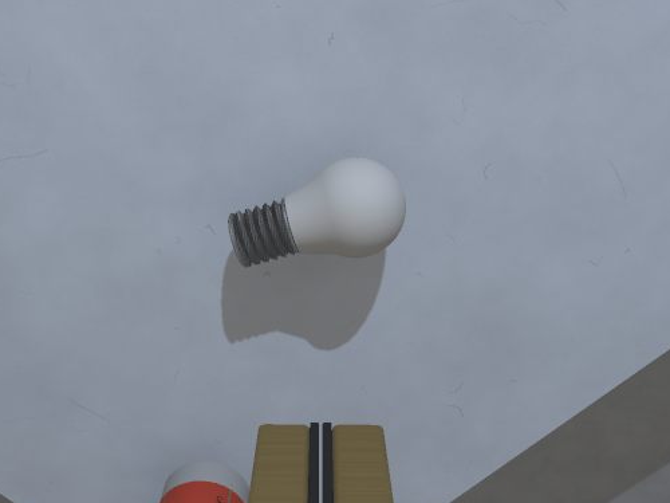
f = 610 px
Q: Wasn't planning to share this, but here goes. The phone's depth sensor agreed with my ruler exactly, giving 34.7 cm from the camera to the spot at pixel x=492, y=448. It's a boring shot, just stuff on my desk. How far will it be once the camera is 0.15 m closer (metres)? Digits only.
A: 0.197
